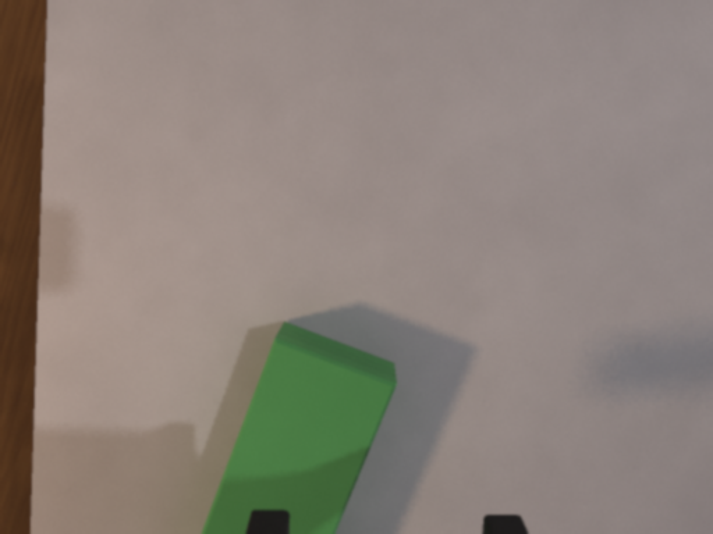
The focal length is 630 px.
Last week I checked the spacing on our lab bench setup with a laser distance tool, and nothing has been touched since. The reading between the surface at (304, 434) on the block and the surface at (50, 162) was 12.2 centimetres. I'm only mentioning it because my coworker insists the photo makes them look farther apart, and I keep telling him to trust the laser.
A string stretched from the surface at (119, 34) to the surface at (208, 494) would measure 15.9 centimetres.
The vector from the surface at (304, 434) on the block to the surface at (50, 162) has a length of 12.2 centimetres.
